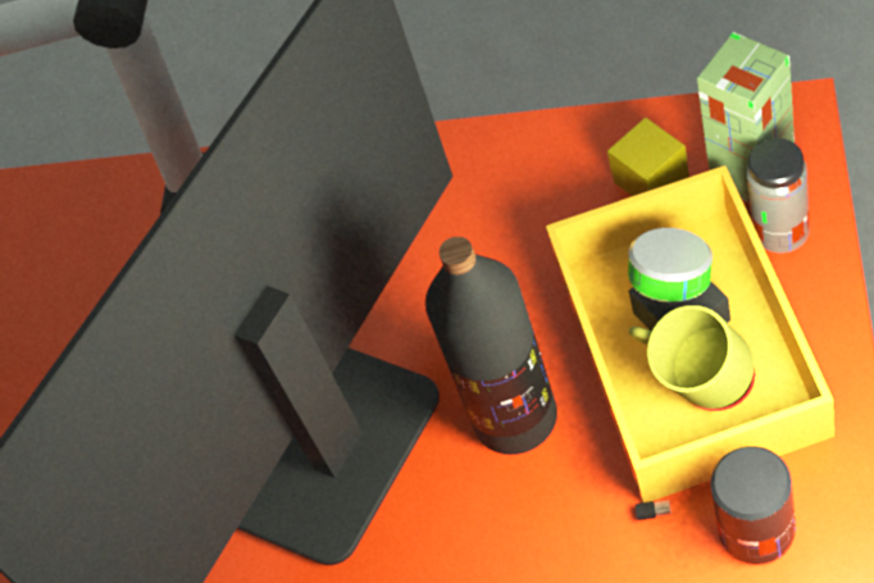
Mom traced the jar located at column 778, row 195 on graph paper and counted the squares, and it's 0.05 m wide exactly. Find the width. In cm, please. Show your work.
Real size ≈ 5.0 cm (your figure)
So the width is 5.0 cm.
